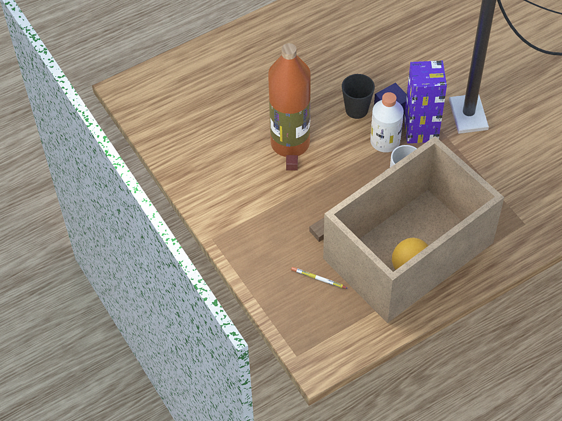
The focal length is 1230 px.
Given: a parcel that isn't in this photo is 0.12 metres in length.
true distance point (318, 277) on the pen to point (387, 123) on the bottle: 0.37 metres.
